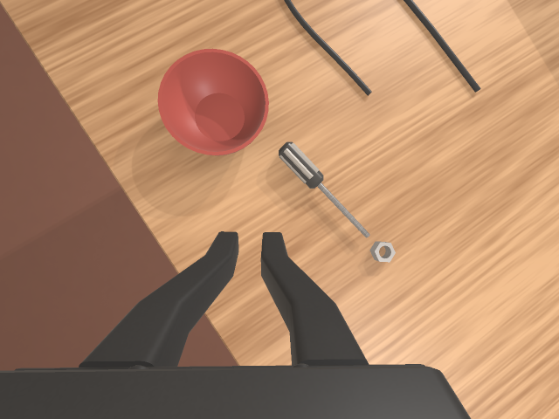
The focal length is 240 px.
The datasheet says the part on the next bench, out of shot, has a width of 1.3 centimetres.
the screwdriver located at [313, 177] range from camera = 22 centimetres
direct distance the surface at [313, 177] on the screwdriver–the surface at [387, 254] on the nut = 11 centimetres
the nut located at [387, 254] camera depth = 24 centimetres
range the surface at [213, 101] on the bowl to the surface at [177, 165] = 7 centimetres
